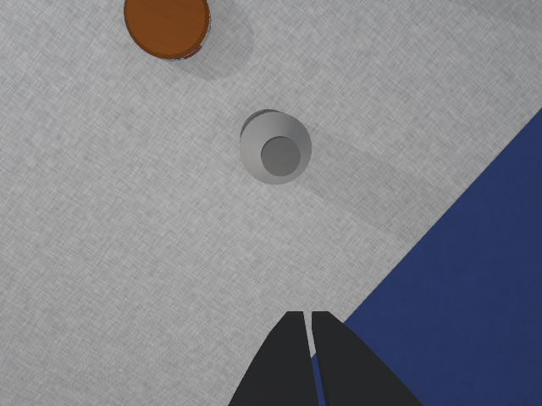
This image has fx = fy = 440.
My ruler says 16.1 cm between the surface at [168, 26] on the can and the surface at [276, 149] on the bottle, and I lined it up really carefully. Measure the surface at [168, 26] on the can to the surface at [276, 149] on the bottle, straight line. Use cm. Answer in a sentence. No need to estimate: it's 16.1 cm.
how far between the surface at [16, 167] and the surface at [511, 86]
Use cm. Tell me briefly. 45.9 cm
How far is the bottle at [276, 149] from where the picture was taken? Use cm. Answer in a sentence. That's 26.7 cm.
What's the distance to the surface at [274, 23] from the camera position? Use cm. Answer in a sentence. The depth is 38.1 cm.
